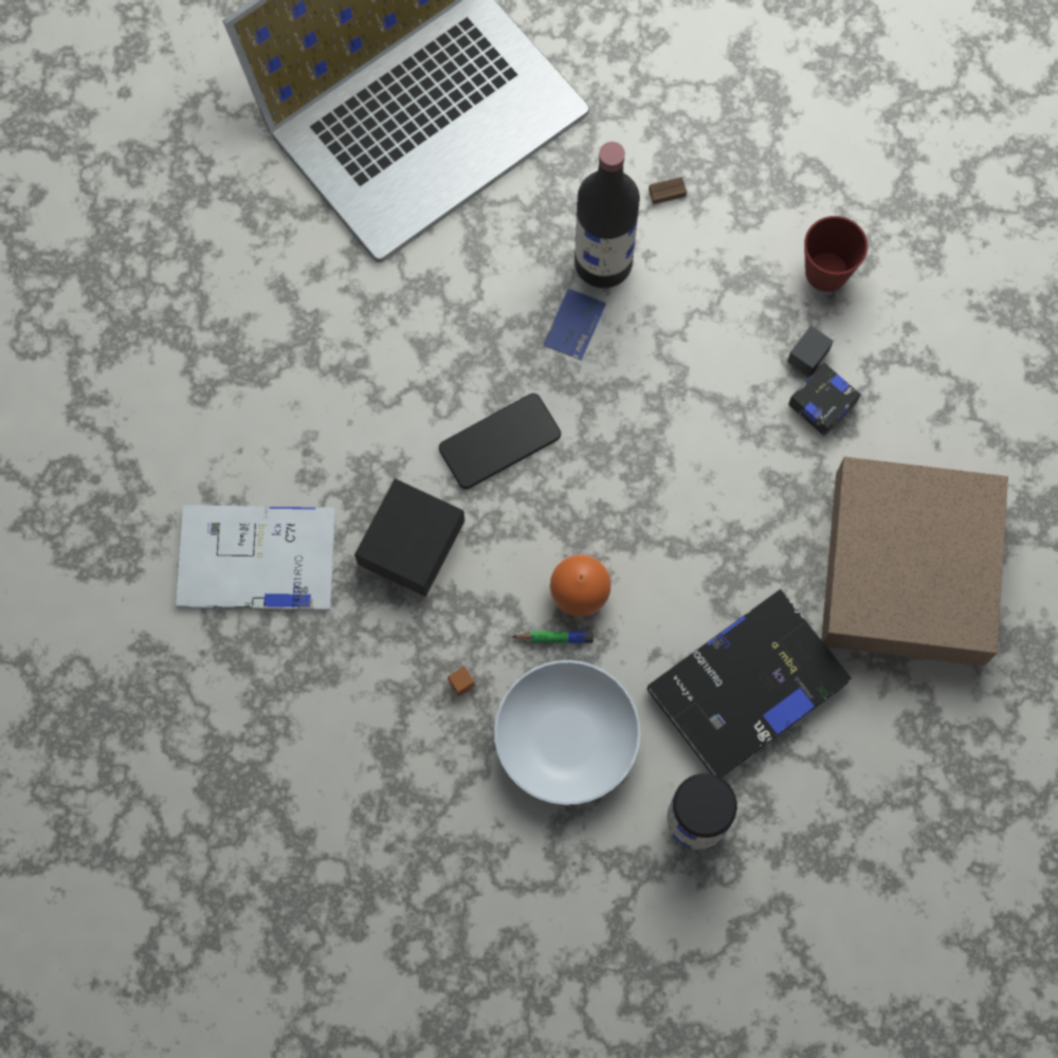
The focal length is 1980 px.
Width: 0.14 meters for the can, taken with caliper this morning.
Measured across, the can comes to 0.14 meters.
